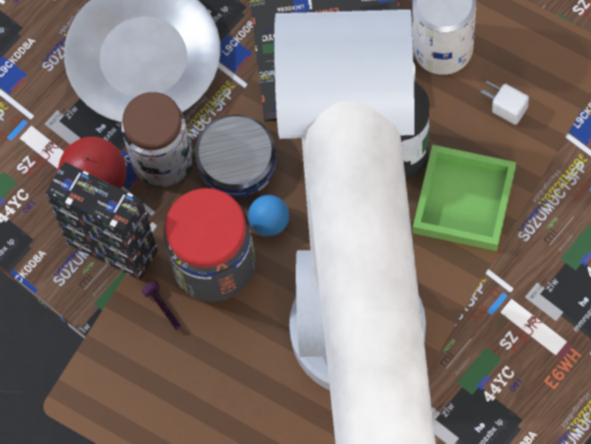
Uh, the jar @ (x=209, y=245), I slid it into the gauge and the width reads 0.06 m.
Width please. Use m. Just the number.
0.06
